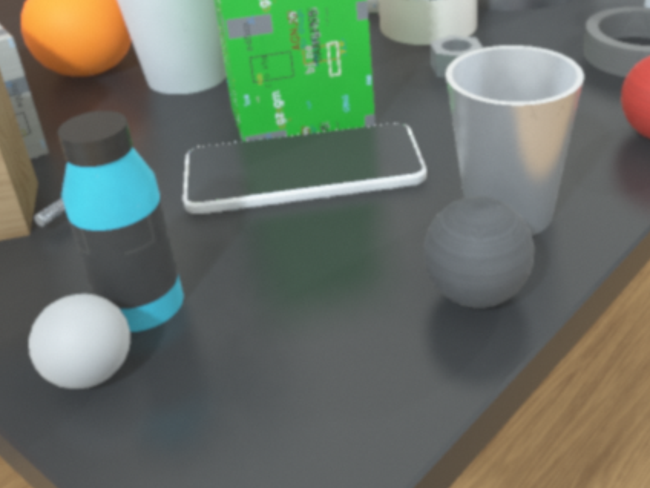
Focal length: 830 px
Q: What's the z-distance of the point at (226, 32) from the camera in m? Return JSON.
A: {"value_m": 0.529}
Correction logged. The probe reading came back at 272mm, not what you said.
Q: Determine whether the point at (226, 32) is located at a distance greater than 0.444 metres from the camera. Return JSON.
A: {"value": false}
